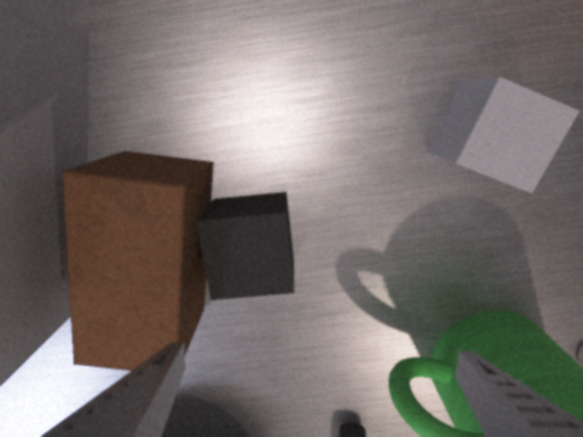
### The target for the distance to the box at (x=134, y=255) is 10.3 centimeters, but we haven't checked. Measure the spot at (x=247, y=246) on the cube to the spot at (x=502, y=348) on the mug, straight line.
Approximately 12.9 centimeters

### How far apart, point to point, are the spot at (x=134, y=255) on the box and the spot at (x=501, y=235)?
Approximately 17.3 centimeters

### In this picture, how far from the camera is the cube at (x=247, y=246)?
Approximately 16 centimeters

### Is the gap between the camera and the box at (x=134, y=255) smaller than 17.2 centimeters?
Yes

